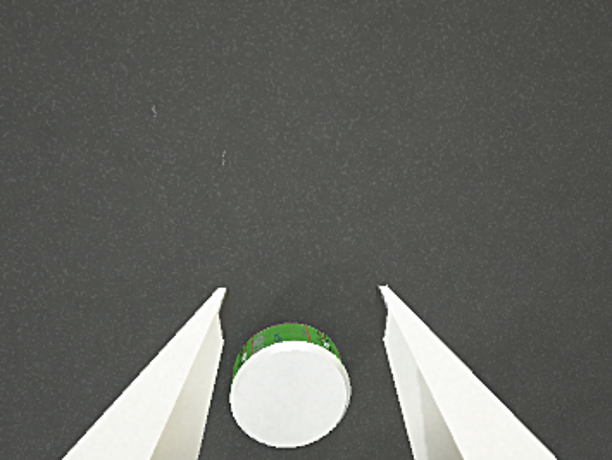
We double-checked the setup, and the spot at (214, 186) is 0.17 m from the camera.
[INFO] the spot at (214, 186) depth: 0.17 m
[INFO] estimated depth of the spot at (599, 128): 0.192 m
